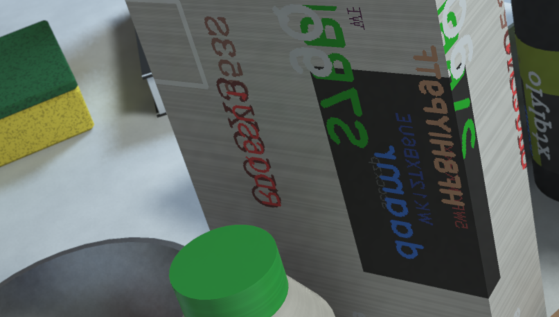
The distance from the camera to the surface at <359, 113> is 266 mm.
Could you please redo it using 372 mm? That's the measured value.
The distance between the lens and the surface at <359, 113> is 372 mm.
